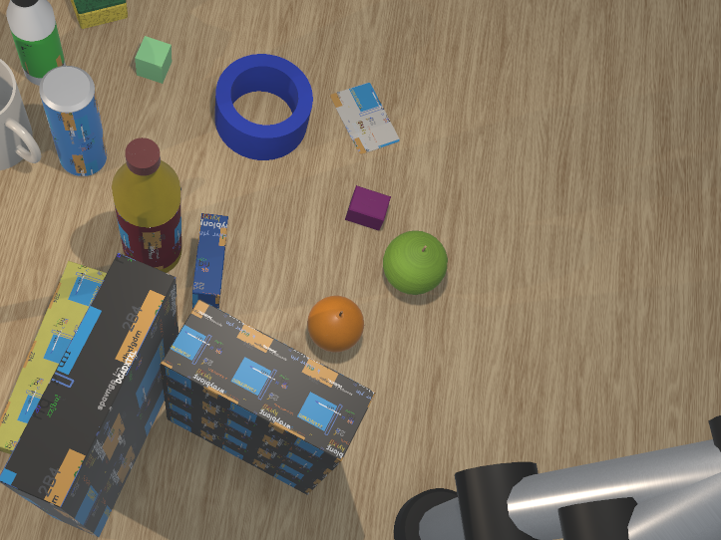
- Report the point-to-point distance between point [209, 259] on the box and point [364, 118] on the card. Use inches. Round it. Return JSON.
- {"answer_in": 11}
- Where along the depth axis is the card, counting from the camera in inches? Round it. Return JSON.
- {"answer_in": 39}
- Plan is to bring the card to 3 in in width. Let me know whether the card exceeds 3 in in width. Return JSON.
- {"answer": false}
